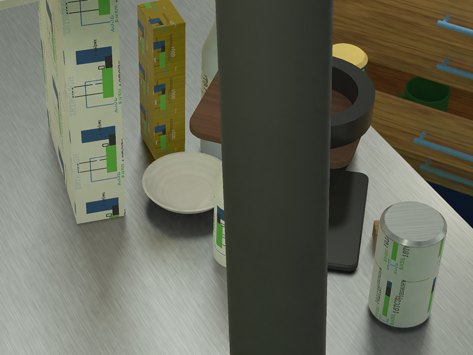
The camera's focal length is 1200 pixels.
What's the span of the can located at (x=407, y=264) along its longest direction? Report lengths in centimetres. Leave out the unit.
13.2
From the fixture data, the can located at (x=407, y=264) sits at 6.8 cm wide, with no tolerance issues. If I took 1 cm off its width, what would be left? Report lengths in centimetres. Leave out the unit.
5.8
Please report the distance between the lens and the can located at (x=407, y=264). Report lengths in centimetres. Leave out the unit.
122.9
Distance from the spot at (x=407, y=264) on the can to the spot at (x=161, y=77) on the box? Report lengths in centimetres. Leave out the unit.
38.3
